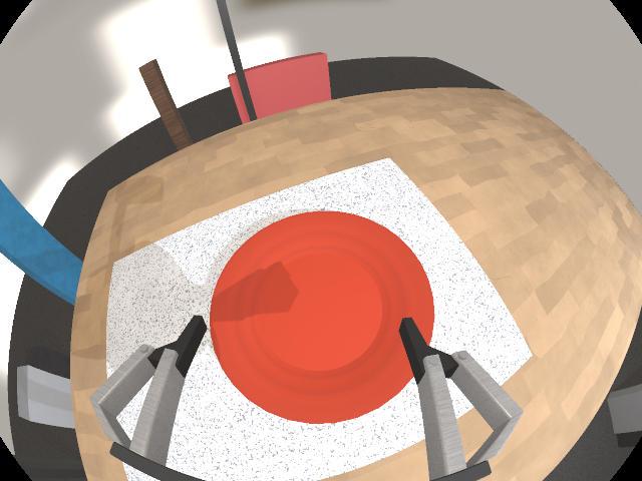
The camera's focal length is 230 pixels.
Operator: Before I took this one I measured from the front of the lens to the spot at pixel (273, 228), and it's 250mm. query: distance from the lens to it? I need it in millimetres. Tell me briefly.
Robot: Using the given value, 250mm.
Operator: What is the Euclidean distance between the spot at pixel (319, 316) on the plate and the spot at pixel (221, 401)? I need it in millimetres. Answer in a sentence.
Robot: It comes to 127mm.
